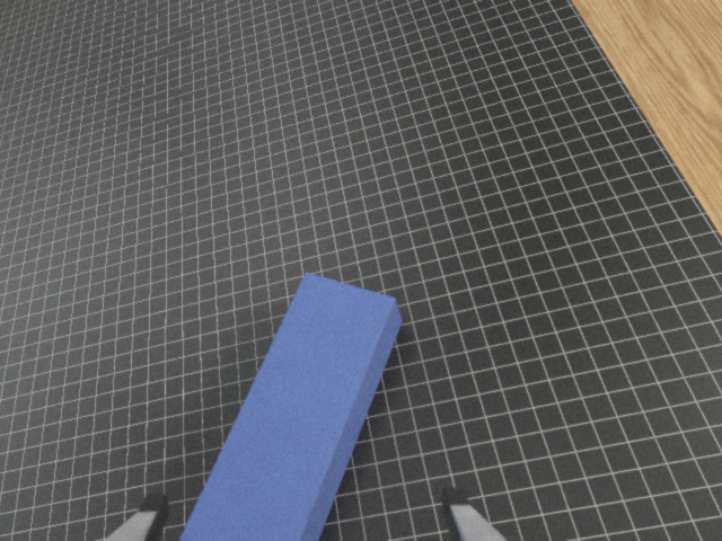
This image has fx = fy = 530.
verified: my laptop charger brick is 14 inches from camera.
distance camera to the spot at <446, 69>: 14.8 inches
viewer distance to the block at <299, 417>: 9.6 inches
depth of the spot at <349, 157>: 14 inches
